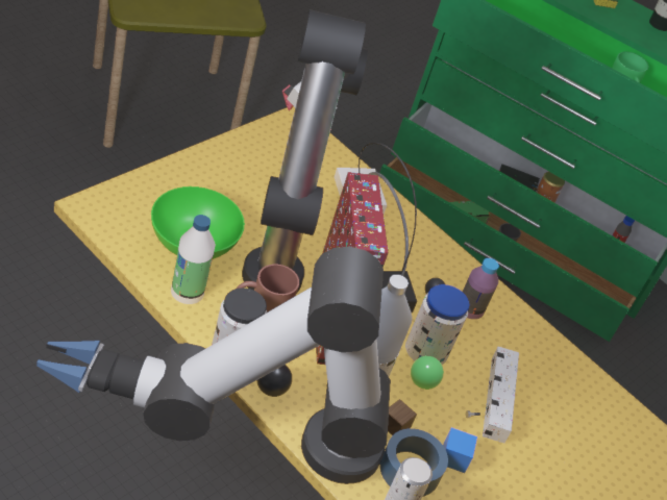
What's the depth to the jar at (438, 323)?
Roughly 2.11m.
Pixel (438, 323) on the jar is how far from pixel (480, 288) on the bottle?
Roughly 0.18m.
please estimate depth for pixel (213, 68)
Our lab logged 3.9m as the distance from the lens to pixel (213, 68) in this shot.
3.9m.
